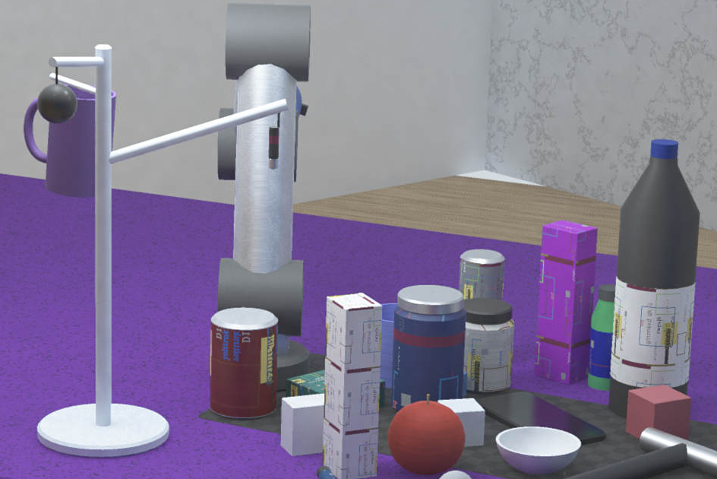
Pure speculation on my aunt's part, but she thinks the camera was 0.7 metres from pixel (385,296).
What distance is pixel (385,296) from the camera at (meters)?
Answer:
2.86 metres.
